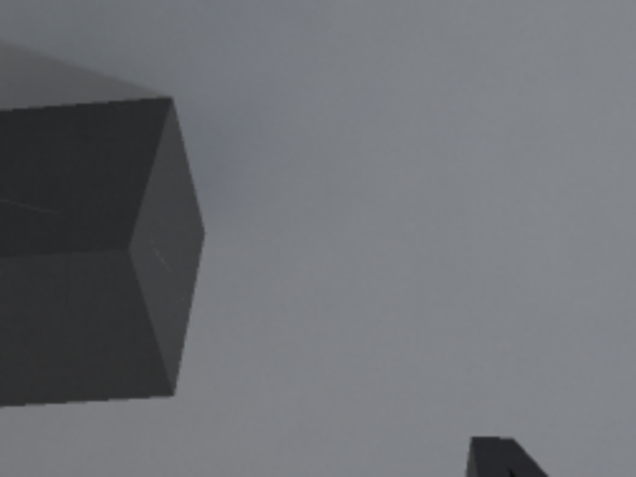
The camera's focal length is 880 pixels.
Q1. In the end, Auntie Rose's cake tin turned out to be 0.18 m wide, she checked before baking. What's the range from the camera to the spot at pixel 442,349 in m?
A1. 0.19

